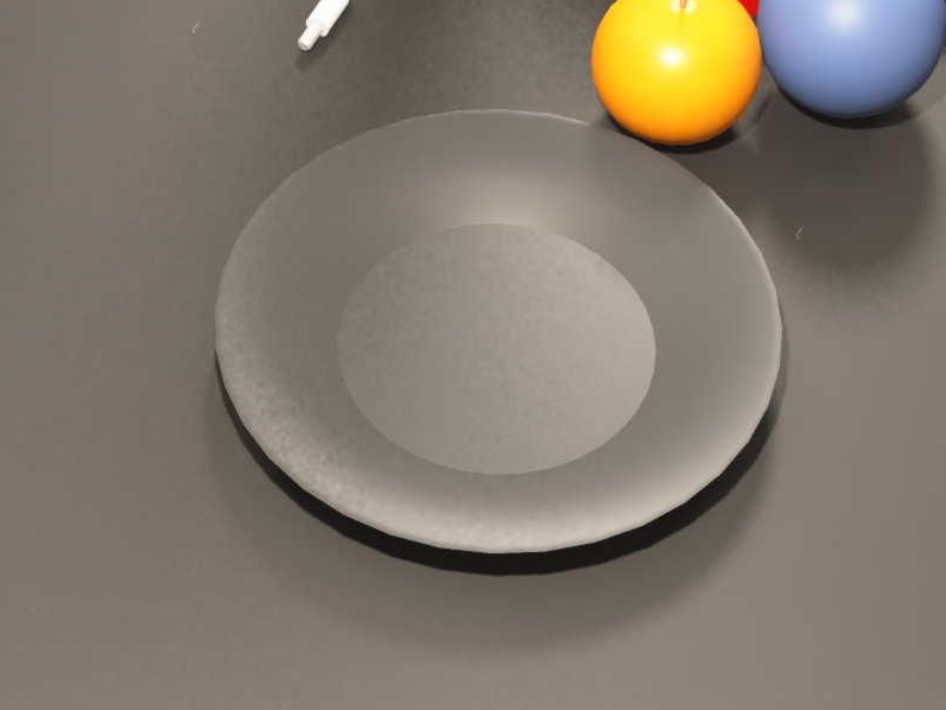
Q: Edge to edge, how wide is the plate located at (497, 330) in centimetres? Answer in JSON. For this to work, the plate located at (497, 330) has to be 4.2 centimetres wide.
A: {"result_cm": 18.7}
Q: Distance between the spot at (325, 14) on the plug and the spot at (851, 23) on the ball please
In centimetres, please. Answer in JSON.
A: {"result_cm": 19.4}
